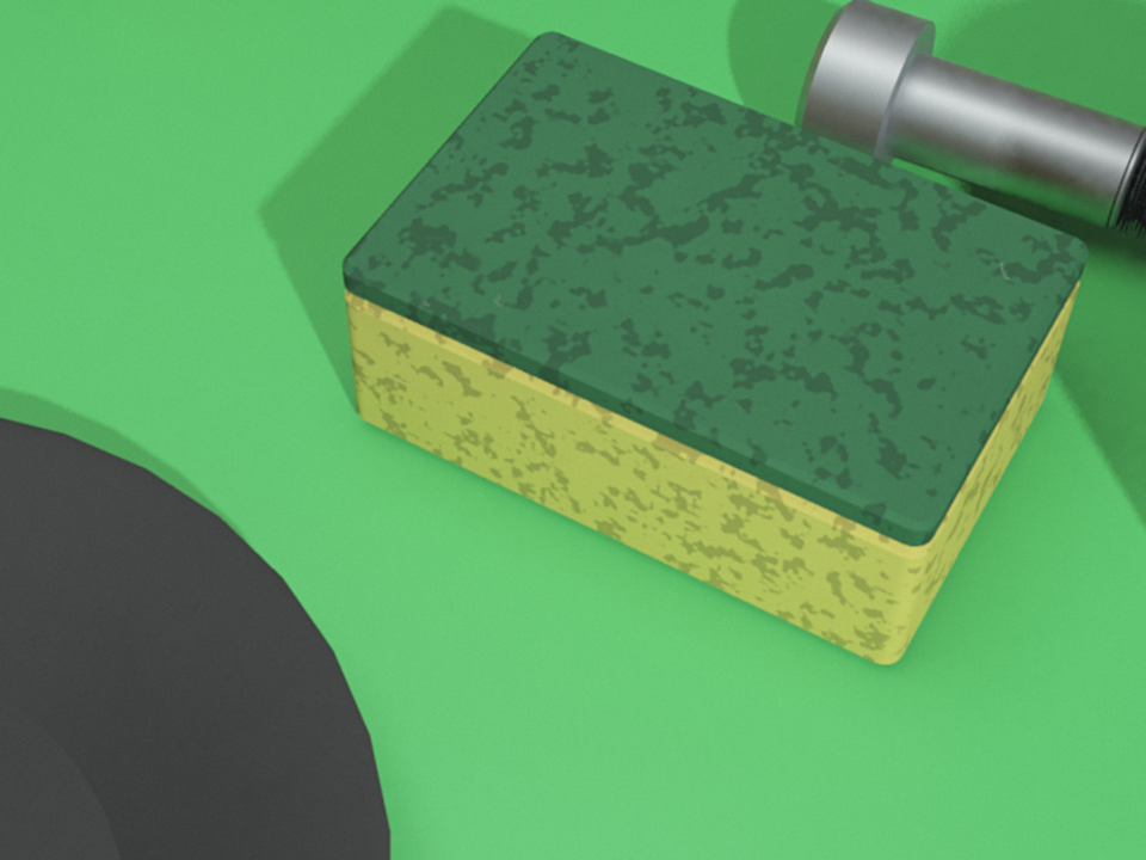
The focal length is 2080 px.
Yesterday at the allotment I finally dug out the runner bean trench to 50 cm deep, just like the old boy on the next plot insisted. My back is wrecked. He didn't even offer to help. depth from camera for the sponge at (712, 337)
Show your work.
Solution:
Physical size ≈ 7.5 cm
Endpoints: (598, 531), (790, 125)
Size in pixels = √((790 − 598)² + (531 − 125)²) = 449 px
Depth = focal length × physical size ÷ size in pixels = 2080 × 7.5 ÷ 449 = 34.7 cm
